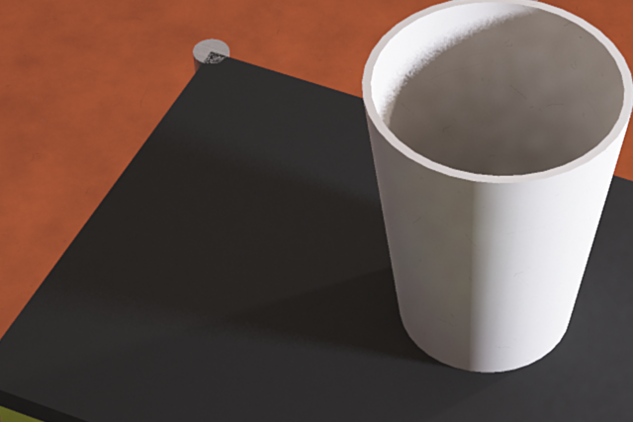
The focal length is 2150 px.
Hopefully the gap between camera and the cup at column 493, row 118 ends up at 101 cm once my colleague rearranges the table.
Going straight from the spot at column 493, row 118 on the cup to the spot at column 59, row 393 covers 18 cm.
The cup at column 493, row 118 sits 75 cm from the camera.
